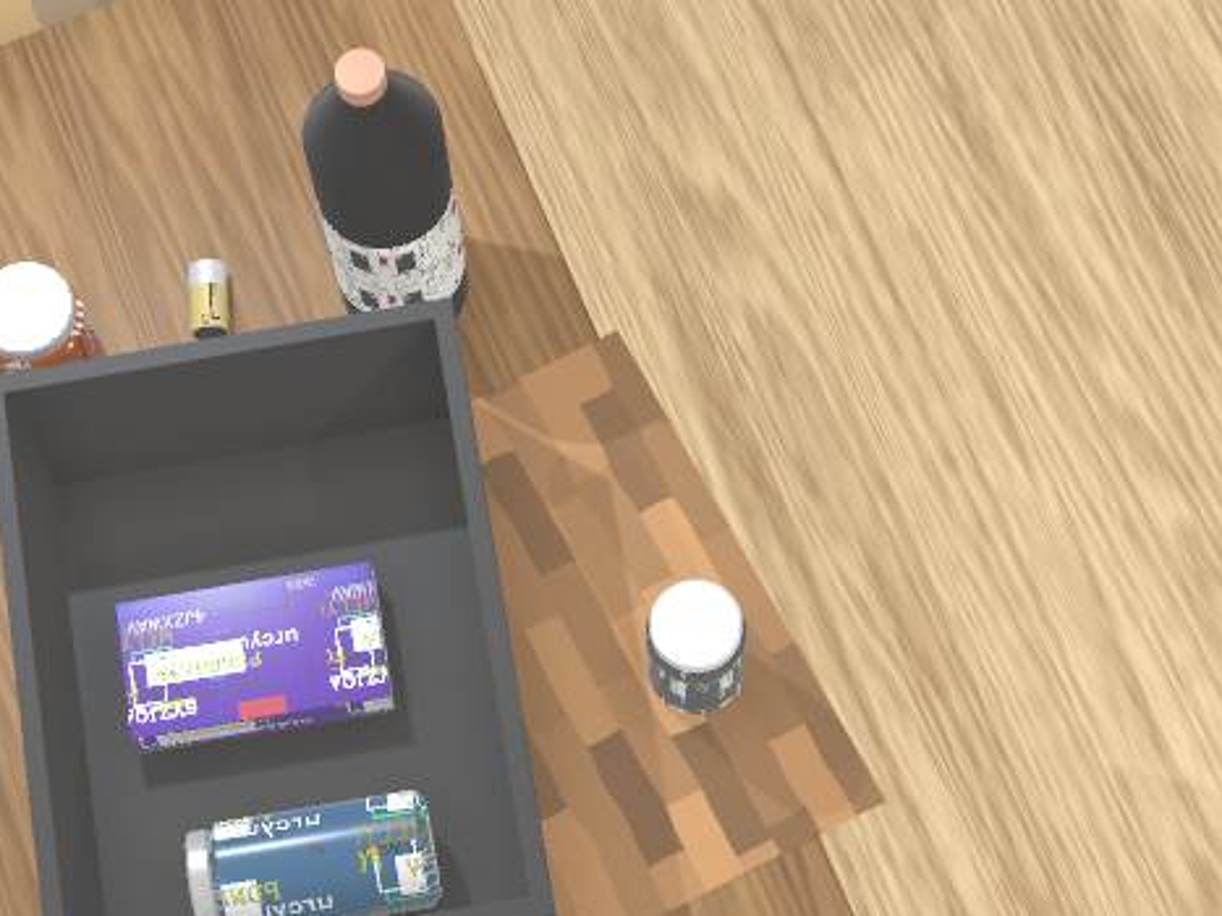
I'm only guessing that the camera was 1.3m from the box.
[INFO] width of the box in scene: 0.1m
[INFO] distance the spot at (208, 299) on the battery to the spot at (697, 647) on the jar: 0.4m
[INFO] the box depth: 2.1m
